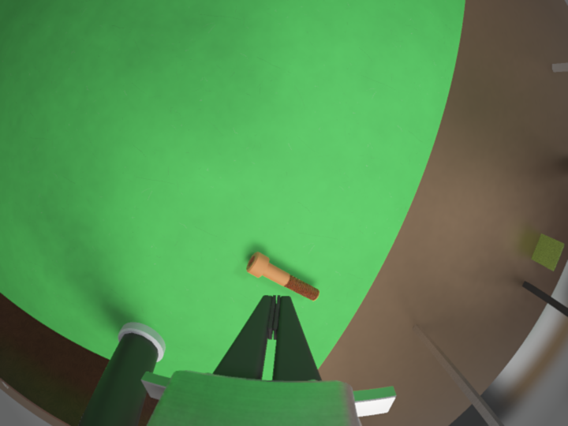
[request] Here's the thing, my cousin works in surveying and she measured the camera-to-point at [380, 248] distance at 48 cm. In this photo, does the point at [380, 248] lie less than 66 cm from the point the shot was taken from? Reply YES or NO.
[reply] YES
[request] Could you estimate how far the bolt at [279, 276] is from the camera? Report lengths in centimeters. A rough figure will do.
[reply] 43
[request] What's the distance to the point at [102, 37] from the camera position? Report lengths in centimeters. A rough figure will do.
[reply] 29
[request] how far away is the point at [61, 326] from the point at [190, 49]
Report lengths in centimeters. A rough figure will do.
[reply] 76
